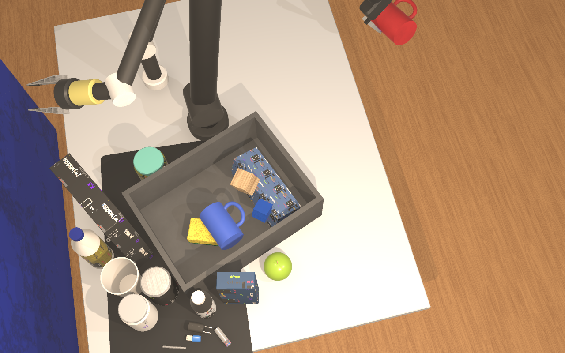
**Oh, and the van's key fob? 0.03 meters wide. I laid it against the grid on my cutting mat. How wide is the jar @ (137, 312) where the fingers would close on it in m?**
0.07

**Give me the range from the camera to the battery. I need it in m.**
1.45

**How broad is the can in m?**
0.07

